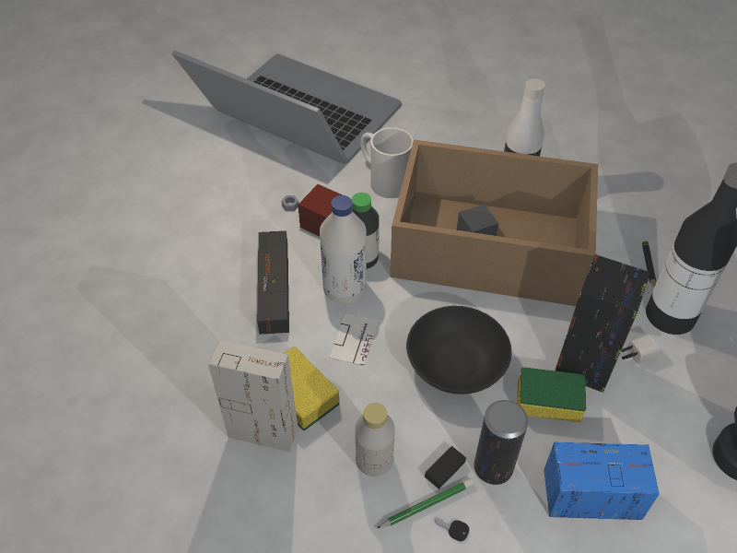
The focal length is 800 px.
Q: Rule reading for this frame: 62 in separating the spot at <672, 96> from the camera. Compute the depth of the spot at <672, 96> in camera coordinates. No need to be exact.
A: 62 in
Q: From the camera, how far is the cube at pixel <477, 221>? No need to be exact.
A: 51 in
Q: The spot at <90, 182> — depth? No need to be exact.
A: 56 in
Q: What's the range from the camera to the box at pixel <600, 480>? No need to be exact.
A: 38 in
